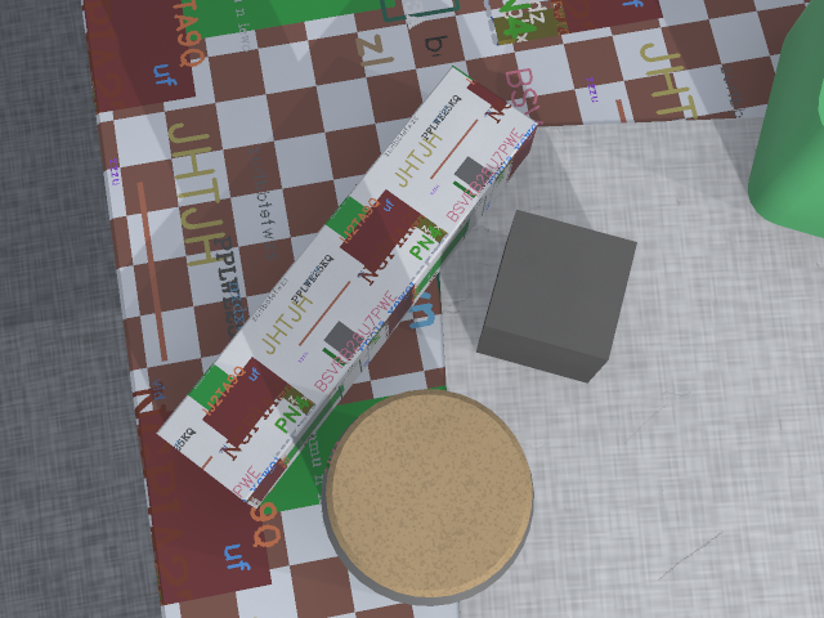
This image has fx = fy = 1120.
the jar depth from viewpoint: 328 millimetres
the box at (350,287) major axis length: 192 millimetres
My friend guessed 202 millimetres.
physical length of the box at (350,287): 192 millimetres
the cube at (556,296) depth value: 431 millimetres
